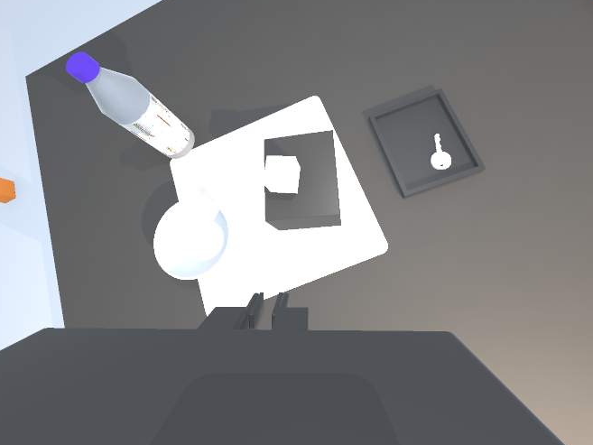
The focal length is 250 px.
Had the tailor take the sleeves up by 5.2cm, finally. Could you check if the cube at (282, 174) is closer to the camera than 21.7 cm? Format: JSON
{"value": false}
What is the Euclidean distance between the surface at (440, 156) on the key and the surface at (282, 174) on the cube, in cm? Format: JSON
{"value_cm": 23.6}
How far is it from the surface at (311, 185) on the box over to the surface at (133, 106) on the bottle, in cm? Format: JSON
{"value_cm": 25.3}
